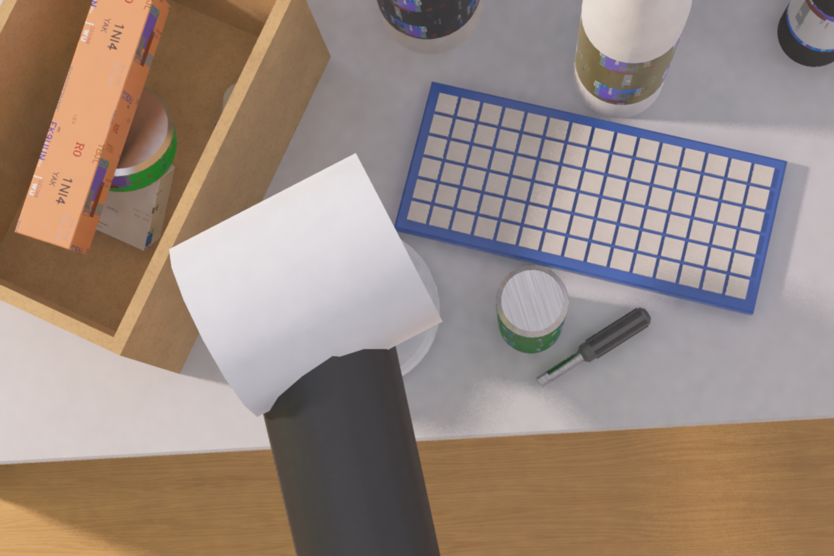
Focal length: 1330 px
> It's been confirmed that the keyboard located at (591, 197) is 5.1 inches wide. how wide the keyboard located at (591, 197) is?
5.1 inches
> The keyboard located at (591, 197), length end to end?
It's 11.7 inches long.
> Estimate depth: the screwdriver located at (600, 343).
Depth: 42 inches.
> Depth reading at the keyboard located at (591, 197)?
The camera is 42.7 inches from the keyboard located at (591, 197).
